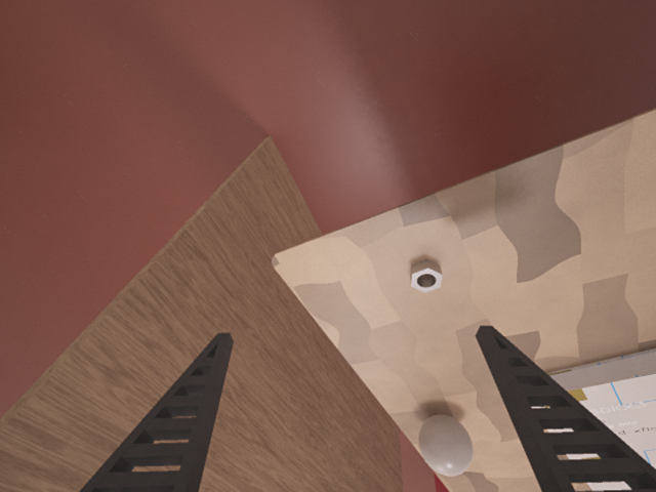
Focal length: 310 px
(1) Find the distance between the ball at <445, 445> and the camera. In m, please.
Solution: 0.238 m.
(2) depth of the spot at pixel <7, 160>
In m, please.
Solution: 1.074 m.
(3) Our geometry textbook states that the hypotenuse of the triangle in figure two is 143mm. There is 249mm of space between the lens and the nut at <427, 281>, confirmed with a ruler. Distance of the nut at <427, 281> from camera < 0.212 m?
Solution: No.
